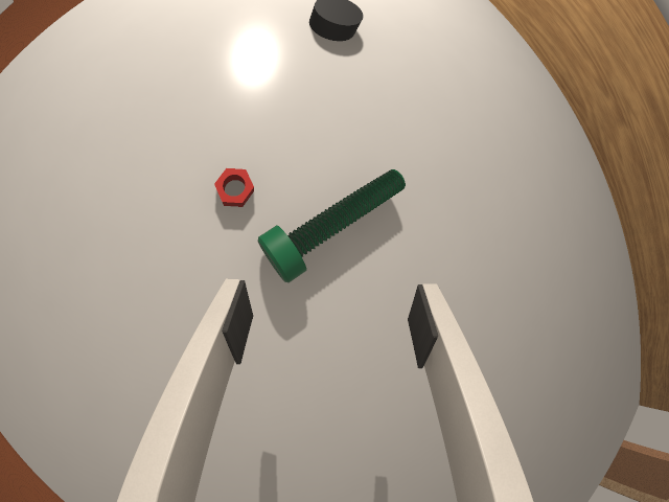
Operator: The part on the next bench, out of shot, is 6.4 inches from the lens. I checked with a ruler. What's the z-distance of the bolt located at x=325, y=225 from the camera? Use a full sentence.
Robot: The bolt located at x=325, y=225 has a depth from the camera of 7.6 inches.
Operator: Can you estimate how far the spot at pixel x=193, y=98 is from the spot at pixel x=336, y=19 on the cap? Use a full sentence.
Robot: The 3D distance between the spot at pixel x=336, y=19 on the cap and the spot at pixel x=193, y=98 comes to 6.2 inches.
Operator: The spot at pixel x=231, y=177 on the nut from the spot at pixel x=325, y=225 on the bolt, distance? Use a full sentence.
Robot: As the crow flies, the spot at pixel x=231, y=177 on the nut to the spot at pixel x=325, y=225 on the bolt is 3.1 inches.
